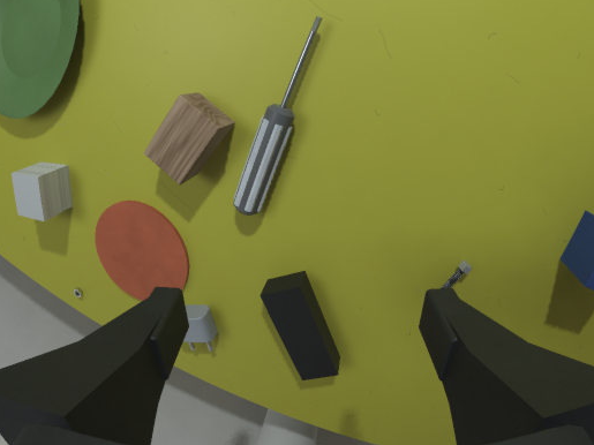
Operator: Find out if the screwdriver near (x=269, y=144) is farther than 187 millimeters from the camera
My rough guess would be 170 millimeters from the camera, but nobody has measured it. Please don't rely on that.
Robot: Yes.
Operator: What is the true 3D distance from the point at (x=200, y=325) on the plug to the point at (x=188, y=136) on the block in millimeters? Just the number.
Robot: 158
